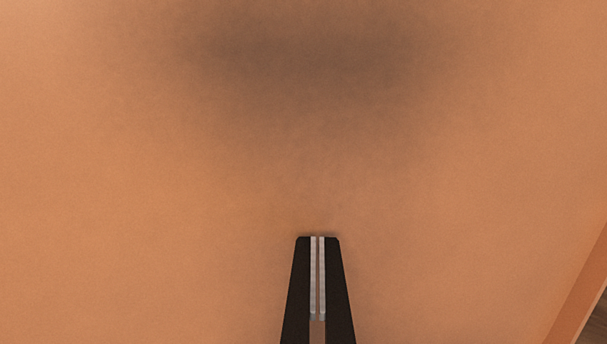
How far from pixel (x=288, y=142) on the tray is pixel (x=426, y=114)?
4.4 cm
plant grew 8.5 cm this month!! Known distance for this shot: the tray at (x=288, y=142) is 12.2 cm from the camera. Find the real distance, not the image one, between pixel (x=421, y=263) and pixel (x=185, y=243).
8.3 cm
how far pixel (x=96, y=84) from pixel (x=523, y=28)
11.8 cm
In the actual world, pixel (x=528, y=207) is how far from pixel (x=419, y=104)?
6.6 cm
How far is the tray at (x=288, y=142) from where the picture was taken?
12.2 cm
